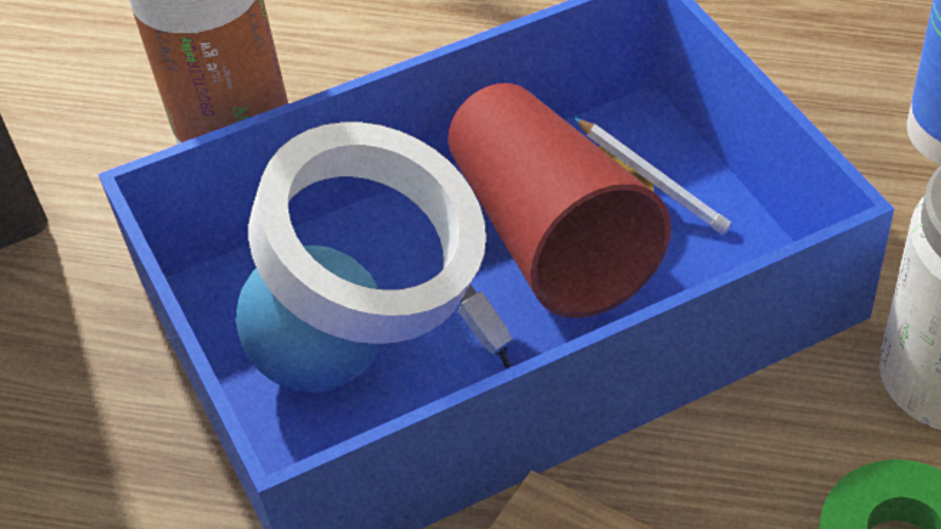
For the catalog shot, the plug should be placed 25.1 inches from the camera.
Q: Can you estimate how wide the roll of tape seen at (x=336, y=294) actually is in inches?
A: About 3.8 inches.
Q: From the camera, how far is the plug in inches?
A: About 26.3 inches.
